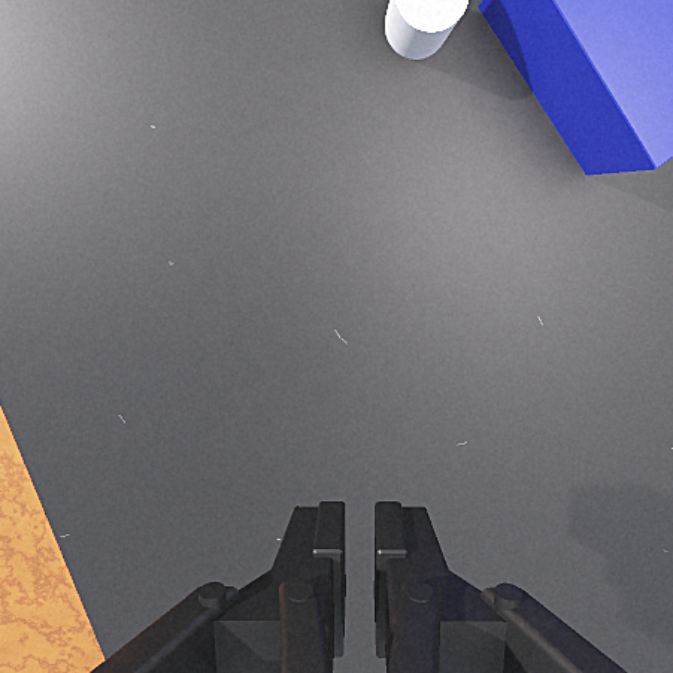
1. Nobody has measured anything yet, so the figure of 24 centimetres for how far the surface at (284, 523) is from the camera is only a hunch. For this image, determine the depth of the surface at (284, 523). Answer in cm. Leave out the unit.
24.8
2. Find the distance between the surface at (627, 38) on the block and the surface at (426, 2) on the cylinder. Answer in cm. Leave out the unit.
5.8
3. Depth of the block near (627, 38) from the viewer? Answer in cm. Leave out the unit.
15.7
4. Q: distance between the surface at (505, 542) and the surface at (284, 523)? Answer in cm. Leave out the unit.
9.7
